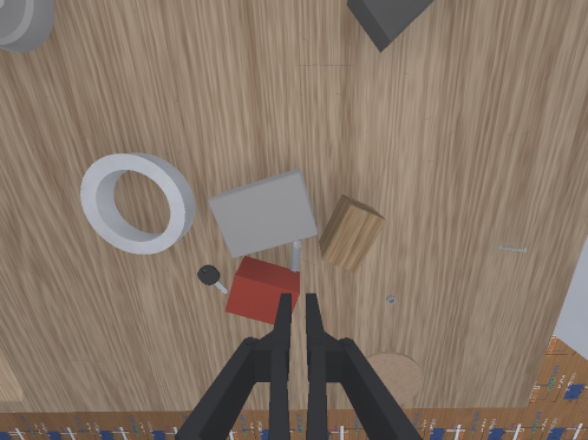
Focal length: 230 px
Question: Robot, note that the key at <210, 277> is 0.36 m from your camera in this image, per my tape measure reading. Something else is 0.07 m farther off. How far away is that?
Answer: 0.43 m

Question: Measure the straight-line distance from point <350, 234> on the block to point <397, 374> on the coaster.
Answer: 0.307 m

